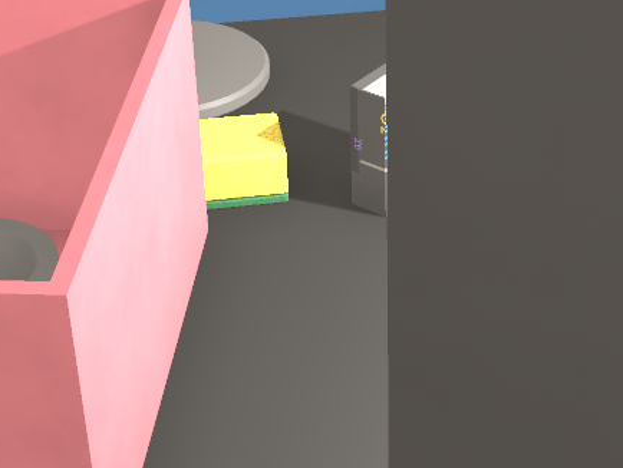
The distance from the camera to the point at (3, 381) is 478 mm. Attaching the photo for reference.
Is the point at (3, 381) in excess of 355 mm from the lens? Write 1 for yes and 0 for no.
1
